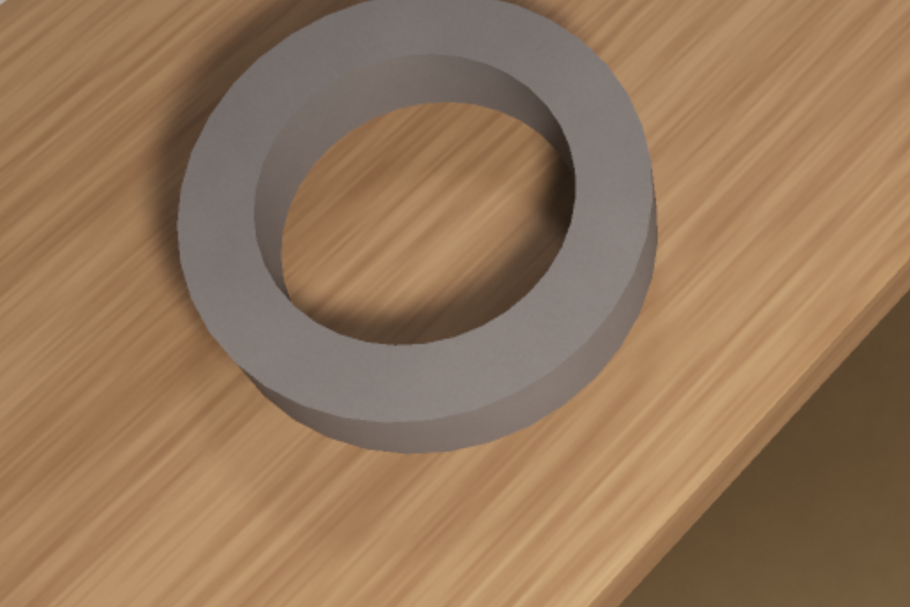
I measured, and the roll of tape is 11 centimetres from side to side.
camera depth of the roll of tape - 39 centimetres
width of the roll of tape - 11 centimetres
